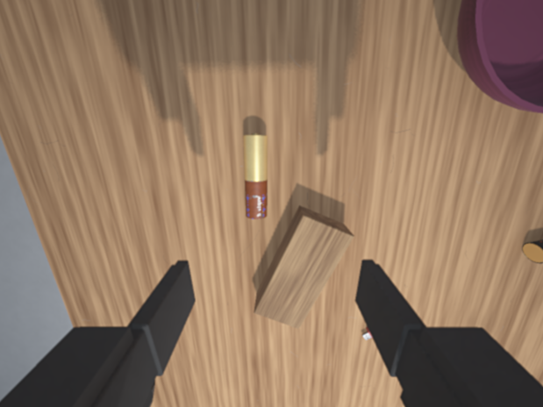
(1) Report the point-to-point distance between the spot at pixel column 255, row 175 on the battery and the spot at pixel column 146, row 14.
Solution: Around 135 mm.
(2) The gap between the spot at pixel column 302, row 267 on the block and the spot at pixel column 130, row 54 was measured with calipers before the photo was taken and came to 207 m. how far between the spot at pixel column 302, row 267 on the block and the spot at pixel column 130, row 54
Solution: About 207 mm, going by the photo. Is 207 m a typo?
